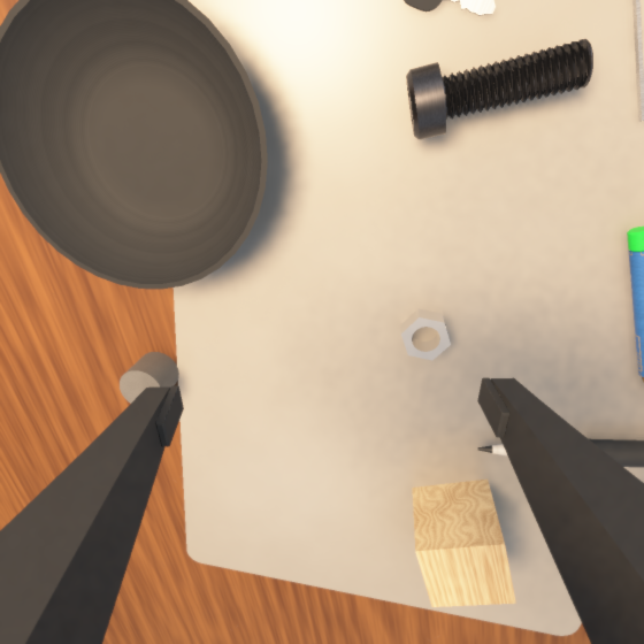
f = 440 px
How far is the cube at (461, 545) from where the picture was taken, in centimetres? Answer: approximately 27.3 cm
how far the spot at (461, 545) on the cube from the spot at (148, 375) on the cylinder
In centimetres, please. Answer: approximately 22.3 cm
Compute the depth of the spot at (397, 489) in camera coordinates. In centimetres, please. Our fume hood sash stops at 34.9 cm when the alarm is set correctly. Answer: approximately 33 cm
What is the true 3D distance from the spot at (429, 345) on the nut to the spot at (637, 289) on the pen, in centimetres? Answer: approximately 11.3 cm
